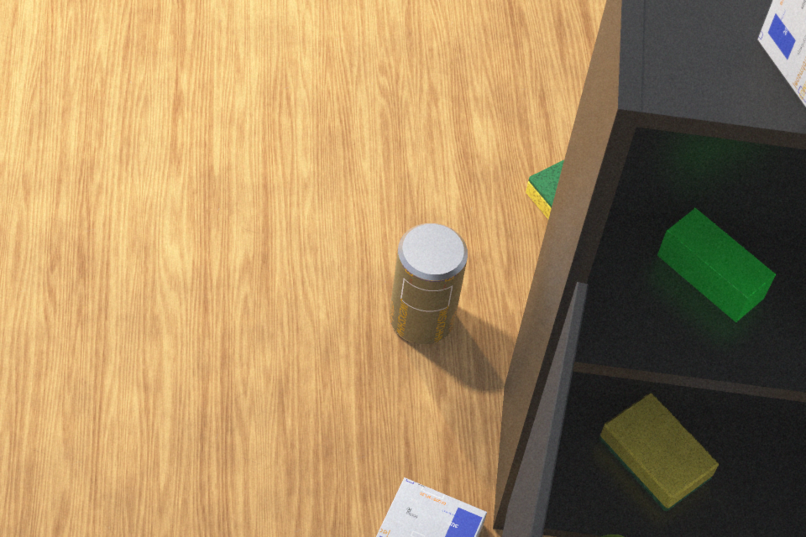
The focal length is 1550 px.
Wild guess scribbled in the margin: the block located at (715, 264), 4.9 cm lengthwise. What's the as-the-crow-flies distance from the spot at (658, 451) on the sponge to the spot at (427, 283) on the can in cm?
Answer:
26.6
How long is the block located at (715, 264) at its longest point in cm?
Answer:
8.9
